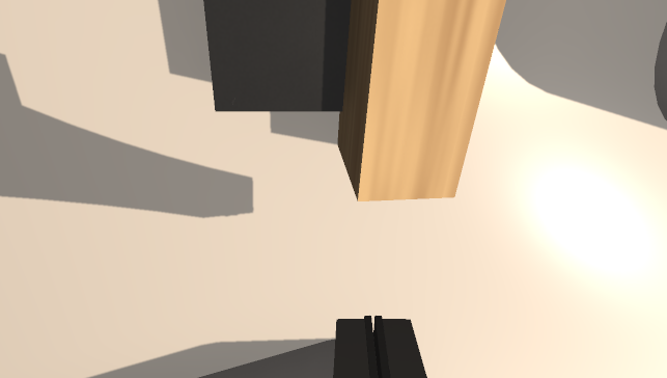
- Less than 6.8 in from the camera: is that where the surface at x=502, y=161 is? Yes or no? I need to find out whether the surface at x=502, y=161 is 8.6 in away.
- yes
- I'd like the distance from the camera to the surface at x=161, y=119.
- 4.8 in
